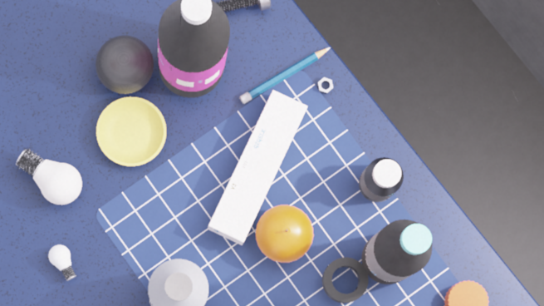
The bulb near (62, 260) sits 6.5 feet from the camera.
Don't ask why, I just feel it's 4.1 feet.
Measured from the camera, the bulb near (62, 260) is 6.5 feet away.
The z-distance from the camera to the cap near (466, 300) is 6.5 feet.
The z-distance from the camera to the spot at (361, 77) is 8.9 feet.
